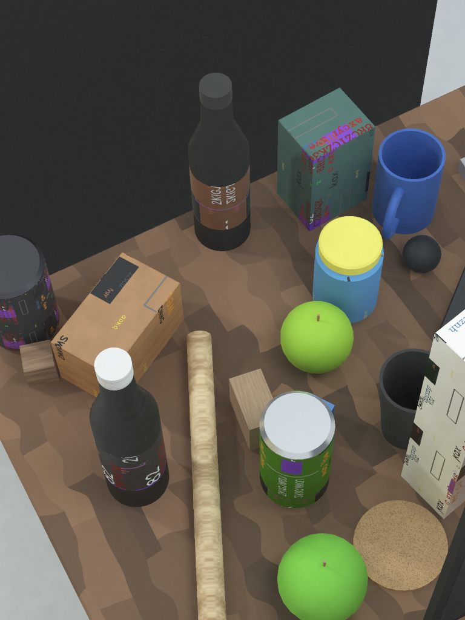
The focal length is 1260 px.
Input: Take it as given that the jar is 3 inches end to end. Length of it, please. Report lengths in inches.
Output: 3
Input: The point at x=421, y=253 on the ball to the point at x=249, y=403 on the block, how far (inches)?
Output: 7.7
